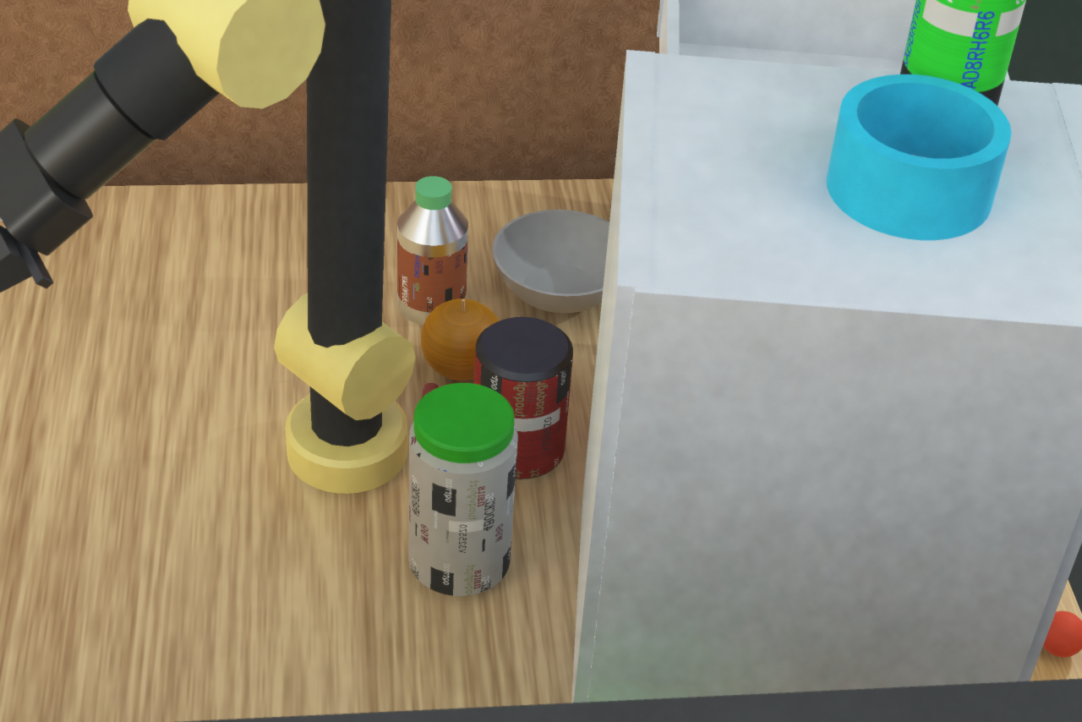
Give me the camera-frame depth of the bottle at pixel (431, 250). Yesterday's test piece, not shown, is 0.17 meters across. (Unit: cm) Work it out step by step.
Real span ≈ 5.8 cm
Edges: (397, 250), (467, 250)
Span in the image = 467 - 397 = 70 px
Focal length ≈ 1740 px
Depth = focal length · real span / span in the image = 1740 · 5.8 / 70 = 144.2 cm
